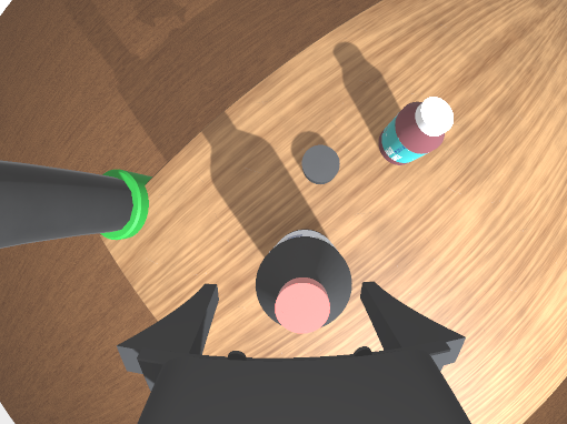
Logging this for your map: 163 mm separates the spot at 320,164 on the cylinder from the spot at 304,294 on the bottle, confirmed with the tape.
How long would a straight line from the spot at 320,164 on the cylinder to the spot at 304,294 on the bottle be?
163 mm
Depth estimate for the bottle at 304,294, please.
143 mm
